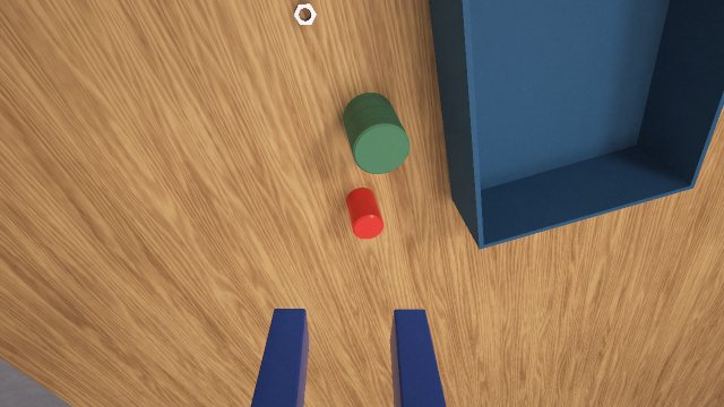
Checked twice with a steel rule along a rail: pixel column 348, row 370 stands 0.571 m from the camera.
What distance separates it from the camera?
0.571 m.

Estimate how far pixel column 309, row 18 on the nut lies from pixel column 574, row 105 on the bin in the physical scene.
Approx. 0.236 m.

